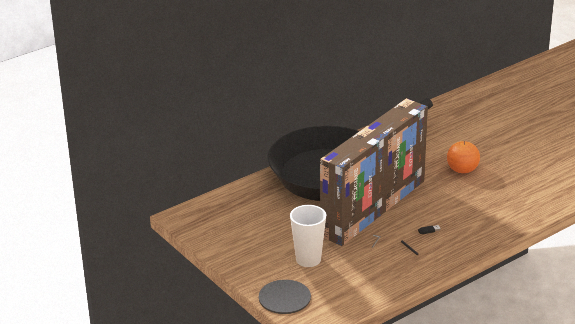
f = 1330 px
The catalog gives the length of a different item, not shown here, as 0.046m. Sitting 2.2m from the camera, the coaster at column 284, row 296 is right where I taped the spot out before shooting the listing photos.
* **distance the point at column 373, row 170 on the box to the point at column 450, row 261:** 0.2m
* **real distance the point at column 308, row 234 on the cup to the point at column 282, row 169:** 0.3m
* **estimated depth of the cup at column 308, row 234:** 2.2m
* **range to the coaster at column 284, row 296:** 2.2m
